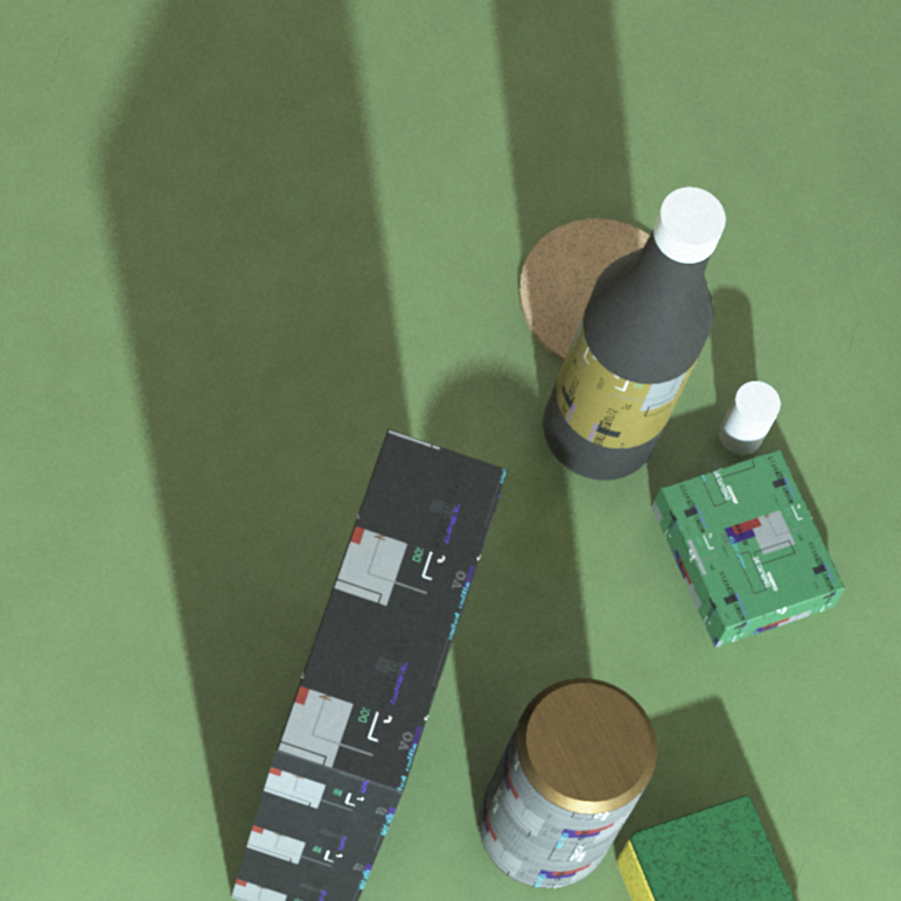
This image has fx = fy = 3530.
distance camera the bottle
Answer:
1.68 m.
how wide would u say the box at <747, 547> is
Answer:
0.07 m.
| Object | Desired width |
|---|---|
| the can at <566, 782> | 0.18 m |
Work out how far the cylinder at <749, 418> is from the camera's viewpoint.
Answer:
1.79 m.
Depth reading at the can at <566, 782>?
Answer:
1.61 m.
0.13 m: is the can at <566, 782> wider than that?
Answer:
No.
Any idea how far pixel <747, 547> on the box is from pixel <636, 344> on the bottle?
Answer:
0.15 m.
